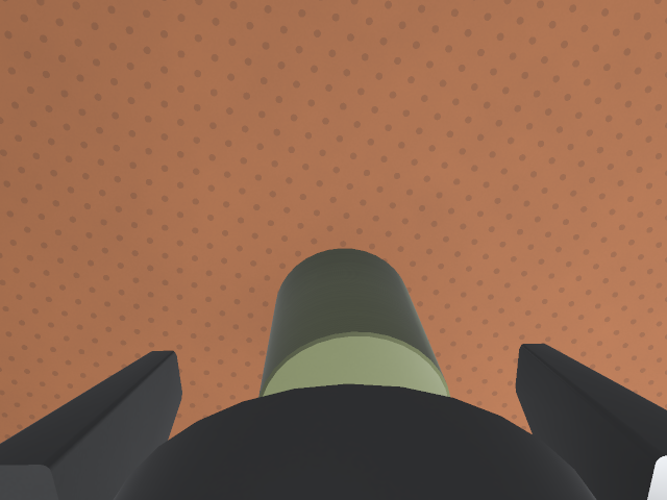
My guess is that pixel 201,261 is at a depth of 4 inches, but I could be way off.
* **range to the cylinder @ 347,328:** 5.5 inches
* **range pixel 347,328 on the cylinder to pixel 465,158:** 3.6 inches
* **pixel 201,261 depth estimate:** 8.1 inches
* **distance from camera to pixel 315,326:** 5.8 inches
